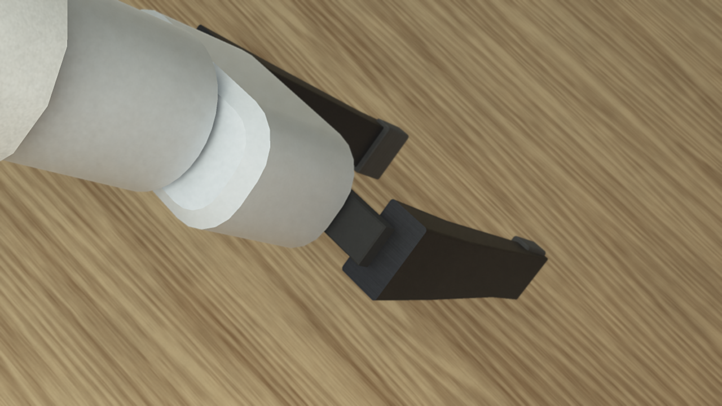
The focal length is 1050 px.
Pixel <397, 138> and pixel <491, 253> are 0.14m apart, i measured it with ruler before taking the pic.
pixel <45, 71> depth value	0.291m
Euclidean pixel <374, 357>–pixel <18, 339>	0.22m
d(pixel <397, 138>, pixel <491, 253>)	0.14m
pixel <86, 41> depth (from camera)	0.313m
